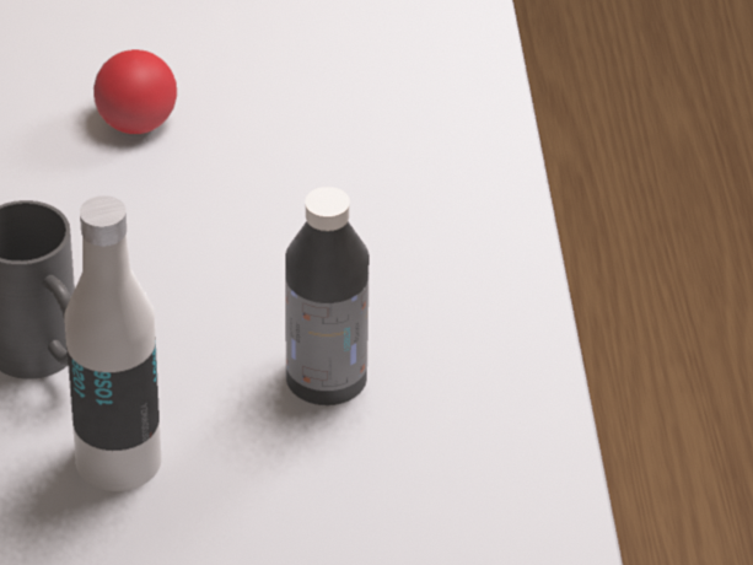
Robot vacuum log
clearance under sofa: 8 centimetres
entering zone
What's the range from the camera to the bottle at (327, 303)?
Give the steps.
Physical size ≈ 5.6 cm
Edge pixels: (285, 296), (367, 296)
Apparent size = 367 − 285 = 82 px
Focal length ≈ 2940 px
Depth = focal length × physical size / apparent size = 2940 × 5.6 / 82 = 200.8 cm
